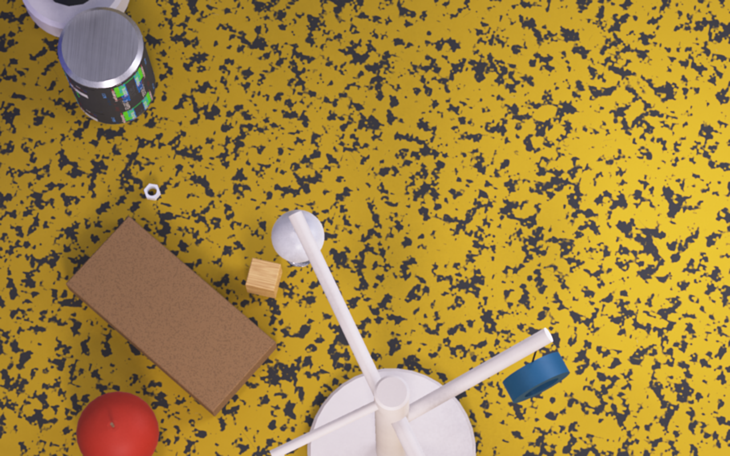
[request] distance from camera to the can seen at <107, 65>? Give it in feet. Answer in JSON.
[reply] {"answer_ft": 6.2}
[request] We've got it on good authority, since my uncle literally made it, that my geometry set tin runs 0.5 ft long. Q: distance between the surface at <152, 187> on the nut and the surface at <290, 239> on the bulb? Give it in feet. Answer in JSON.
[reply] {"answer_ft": 0.8}
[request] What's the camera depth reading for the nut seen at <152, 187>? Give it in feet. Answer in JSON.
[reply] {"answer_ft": 6.4}
